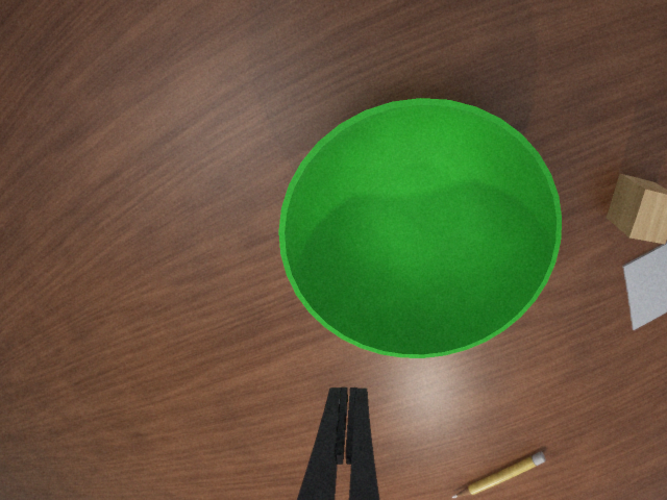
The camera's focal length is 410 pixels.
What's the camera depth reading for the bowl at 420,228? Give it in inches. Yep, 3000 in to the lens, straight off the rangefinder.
It looks closer to 9.9 in, so I'd double-check that 3000 in.
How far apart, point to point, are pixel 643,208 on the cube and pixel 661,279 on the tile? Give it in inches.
3.9 in
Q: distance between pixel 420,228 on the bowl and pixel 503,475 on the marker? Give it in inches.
11.8 in
